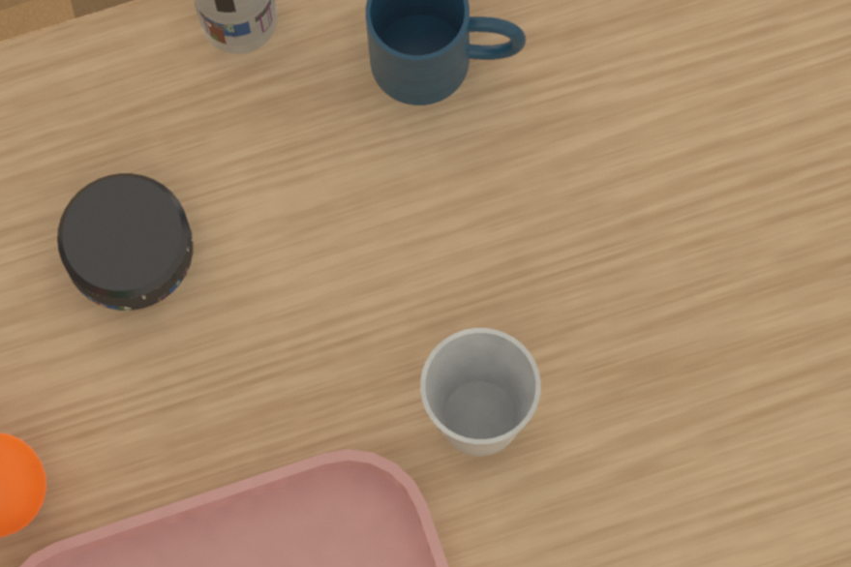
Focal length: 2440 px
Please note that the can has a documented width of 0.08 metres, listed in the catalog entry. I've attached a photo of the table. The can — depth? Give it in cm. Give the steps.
True size = 8.0 cm (given)
Opposite edges: (62, 263), (187, 221)
Size in pixels = √((187 − 62)² + (263 − 221)²) = 132 px
Depth = focal length × true size / size in pixels = 2440 × 8.0 / 132 = 147.9 cm
